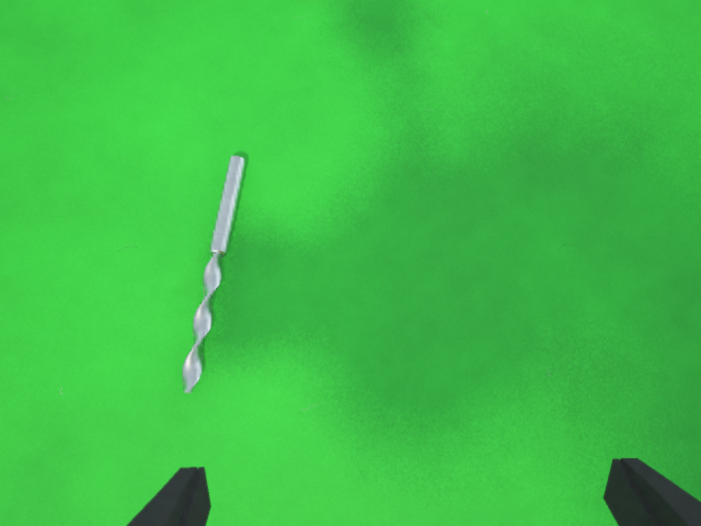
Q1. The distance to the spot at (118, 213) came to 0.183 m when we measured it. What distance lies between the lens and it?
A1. The camera is separated from the spot at (118, 213) by 0.183 m.

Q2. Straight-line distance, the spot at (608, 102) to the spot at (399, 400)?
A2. From the spot at (608, 102) to the spot at (399, 400) it is 0.157 m.

